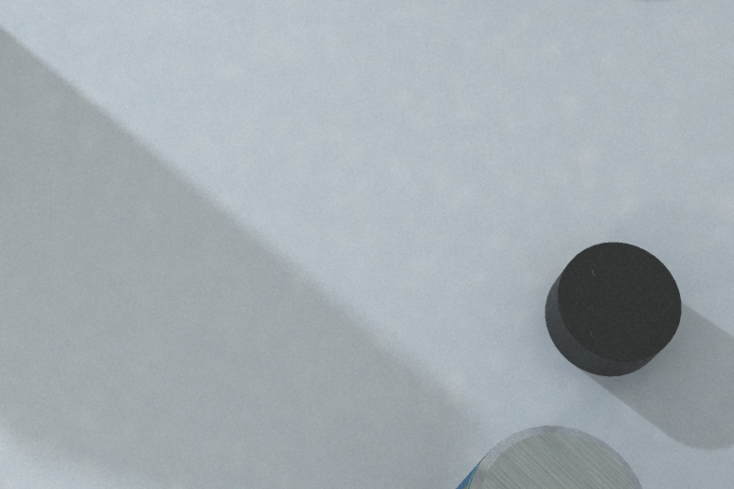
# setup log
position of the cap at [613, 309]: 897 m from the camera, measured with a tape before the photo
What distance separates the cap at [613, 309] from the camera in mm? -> That 897 m doesn't fit this picture. I'd estimate 897 millimetres.
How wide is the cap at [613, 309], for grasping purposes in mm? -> about 63 millimetres
